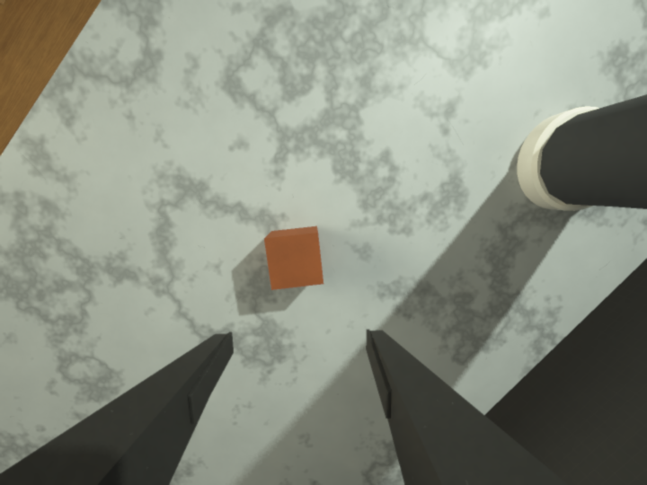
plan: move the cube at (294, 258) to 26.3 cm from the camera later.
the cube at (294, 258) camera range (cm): 22.1
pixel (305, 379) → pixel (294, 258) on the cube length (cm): 15
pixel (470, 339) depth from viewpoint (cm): 29
